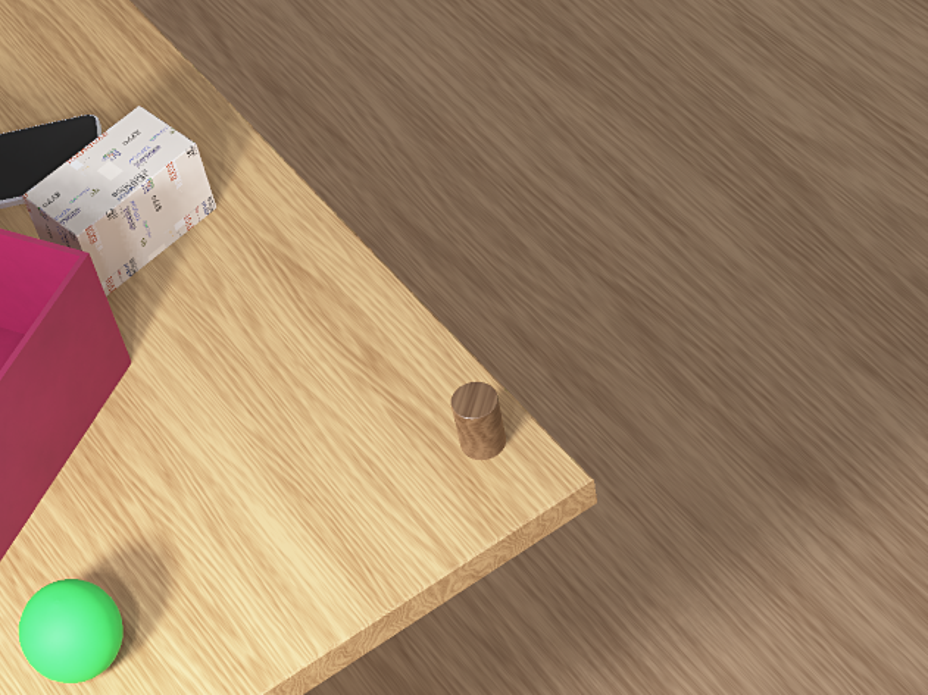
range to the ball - 4.8 ft
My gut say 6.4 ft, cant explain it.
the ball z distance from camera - 4.8 ft
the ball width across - 0.2 ft
